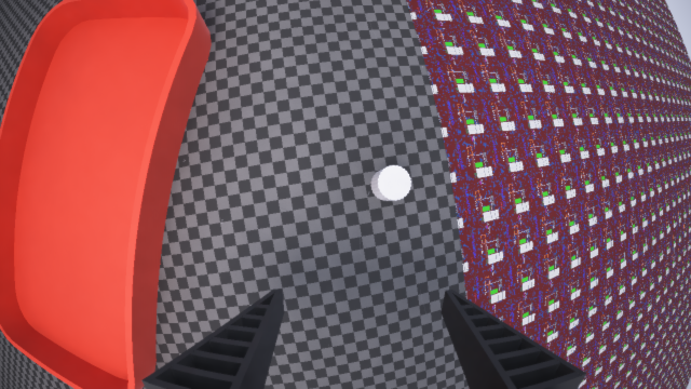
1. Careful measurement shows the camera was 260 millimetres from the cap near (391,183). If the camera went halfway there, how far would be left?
130 millimetres
